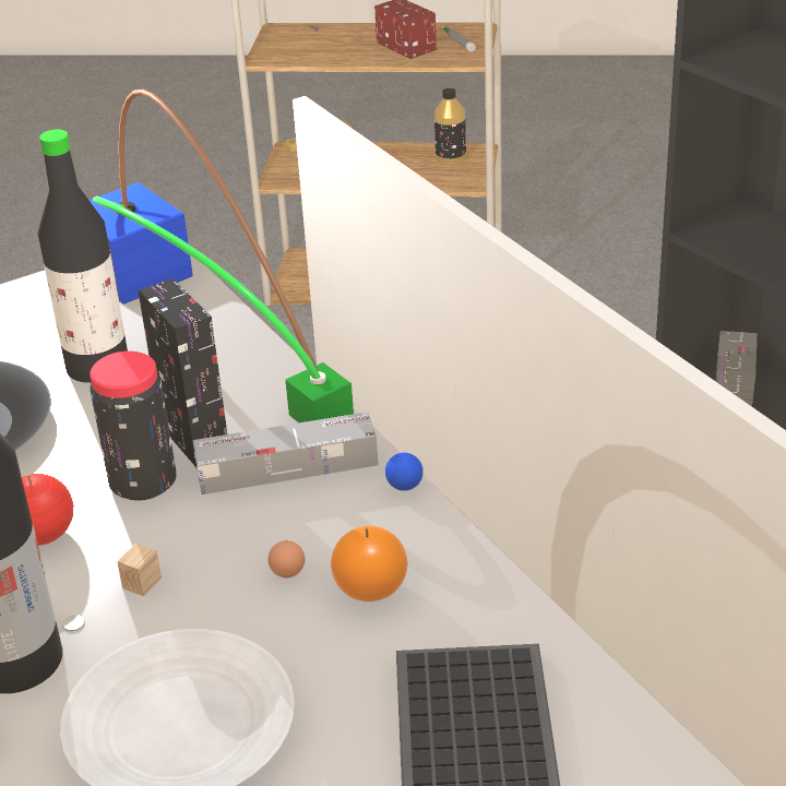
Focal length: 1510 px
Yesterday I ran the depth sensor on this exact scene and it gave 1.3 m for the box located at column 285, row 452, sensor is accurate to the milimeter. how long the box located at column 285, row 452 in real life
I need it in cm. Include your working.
Distance ~ 130.0 cm, as given
Opposite edges: (197, 467), (375, 437)
Size in pixels = sqrt((375 - 197)**2 + (467 - 437)**2) = 181 px
True size = distance * size in pixels / focal length = 130.0 * 181 / 1510 = 15.6 cm
